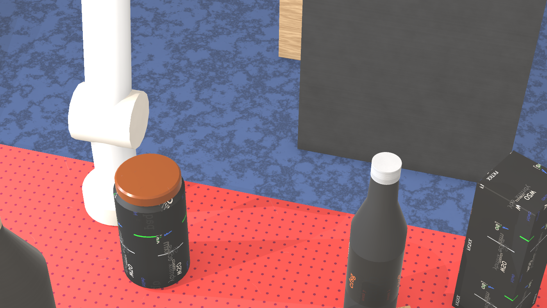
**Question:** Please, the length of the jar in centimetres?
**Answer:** 16.3

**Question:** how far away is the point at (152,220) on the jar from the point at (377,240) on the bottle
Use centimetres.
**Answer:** 24.7

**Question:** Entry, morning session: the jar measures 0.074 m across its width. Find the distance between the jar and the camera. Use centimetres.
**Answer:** 103.9

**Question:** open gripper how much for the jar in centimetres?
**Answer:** 7.4

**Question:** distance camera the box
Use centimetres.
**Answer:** 98.9

